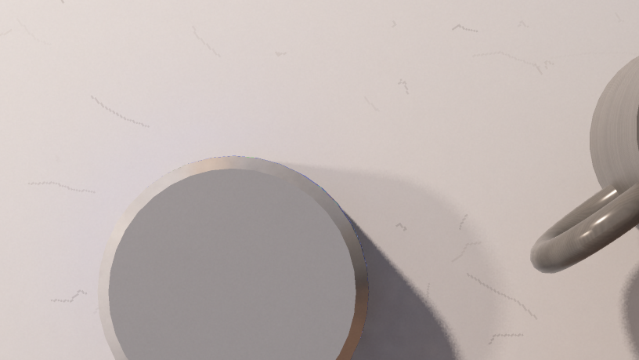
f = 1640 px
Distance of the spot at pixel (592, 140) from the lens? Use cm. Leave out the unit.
53.9
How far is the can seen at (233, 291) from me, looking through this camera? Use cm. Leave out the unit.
51.2
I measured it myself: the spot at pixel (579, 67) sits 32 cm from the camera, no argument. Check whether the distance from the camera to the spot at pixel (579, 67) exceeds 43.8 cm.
nope
